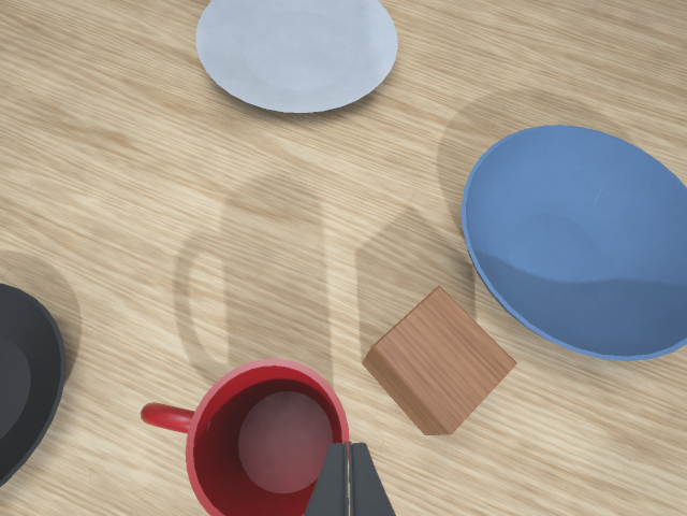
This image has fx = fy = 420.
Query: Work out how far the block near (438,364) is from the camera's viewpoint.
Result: Approximately 234 mm
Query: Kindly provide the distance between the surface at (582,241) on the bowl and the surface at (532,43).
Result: Approximately 228 mm
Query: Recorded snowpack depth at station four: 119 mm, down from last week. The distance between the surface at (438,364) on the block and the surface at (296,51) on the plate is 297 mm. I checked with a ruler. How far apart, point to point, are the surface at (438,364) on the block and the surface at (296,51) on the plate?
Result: 297 mm
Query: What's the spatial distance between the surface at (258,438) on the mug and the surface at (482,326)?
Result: Approximately 160 mm
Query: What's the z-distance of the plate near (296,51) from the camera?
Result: Approximately 369 mm
